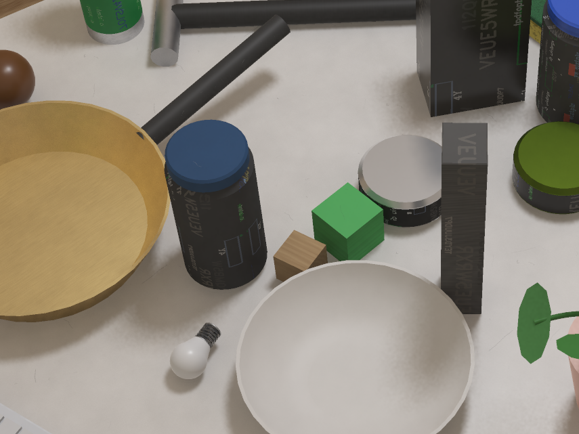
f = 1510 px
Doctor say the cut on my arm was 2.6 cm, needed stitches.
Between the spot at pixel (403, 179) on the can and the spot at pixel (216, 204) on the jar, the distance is 19.7 cm.
